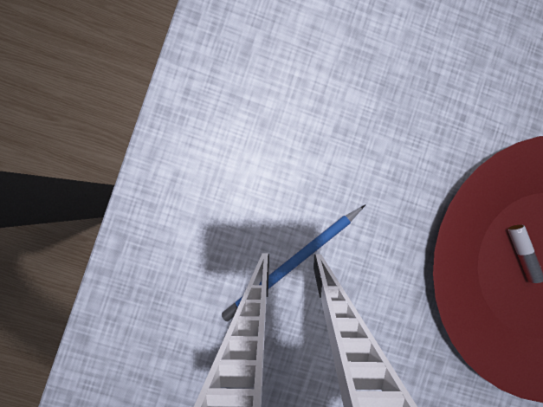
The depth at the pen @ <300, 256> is 21.1 cm.
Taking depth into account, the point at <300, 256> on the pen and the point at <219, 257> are 5.9 cm apart.
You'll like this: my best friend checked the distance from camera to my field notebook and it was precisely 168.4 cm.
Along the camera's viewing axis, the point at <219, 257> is 21.4 cm out.
